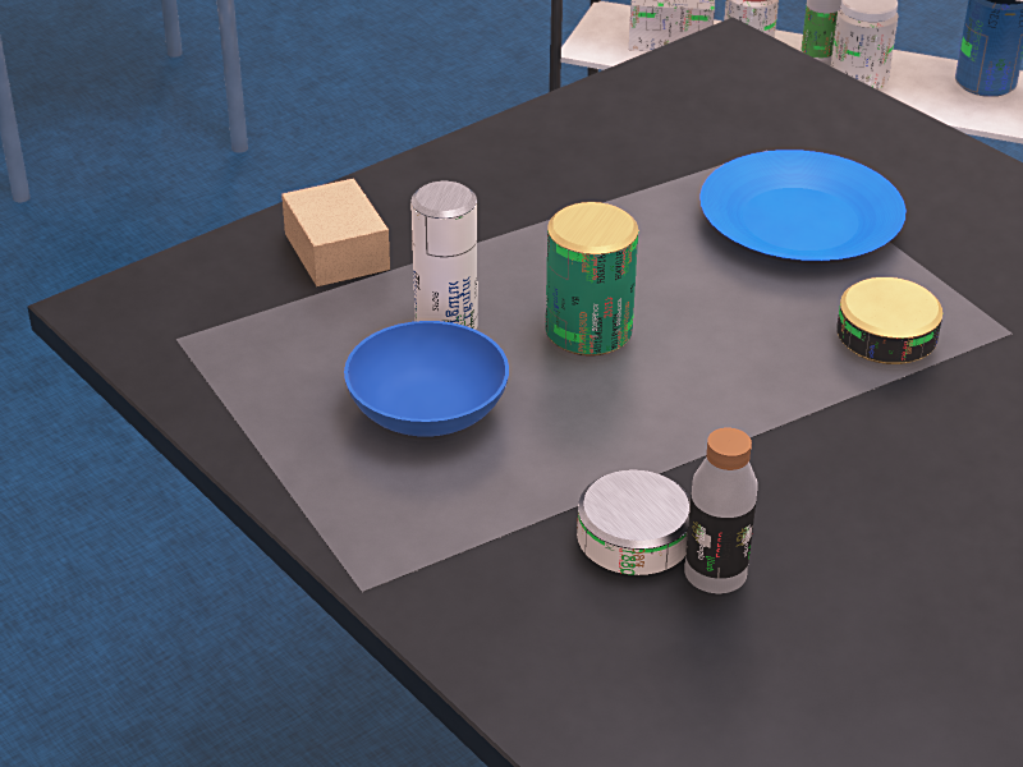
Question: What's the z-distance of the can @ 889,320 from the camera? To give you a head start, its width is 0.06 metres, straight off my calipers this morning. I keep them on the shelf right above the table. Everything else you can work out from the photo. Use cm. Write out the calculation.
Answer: Actual size = 6.0 cm (given)
Endpoints: (838, 312), (939, 329)
Size in the image = sqrt((939 - 838)^2 + (329 - 312)^2) = 102 px
Focal length ≈ 1820 px
Depth = focal length * actual size / size in the image = 1820 * 6.0 / 102 = 107.1 cm
